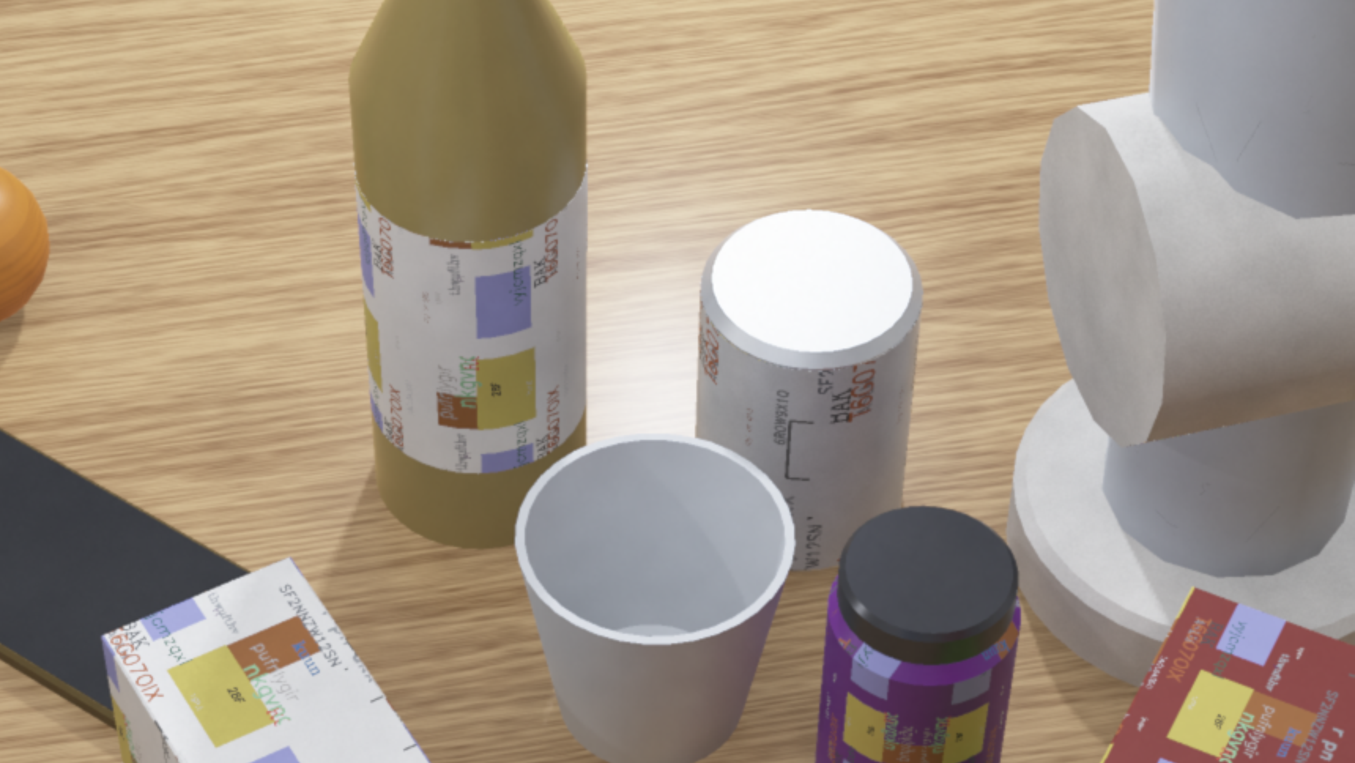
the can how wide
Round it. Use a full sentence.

The span of the can from edge to edge is 7 cm.

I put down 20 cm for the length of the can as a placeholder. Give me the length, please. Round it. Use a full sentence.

The span of the can along its longest direction is 13 cm.

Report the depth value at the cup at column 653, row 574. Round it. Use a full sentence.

Relative to the camera, the cup at column 653, row 574 sits at a depth of 118 cm.

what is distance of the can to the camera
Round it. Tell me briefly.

The camera is separated from the can by 114 cm.

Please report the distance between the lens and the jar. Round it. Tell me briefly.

The jar sits 107 cm from the camera.

